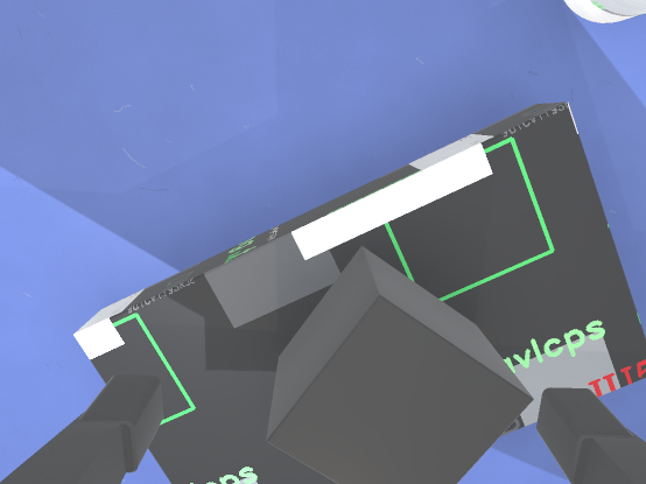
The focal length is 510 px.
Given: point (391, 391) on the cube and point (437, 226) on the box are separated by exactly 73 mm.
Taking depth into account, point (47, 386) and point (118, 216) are 94 mm apart.
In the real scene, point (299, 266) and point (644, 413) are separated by 193 mm, point to point.
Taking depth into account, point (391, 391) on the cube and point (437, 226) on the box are 73 mm apart.
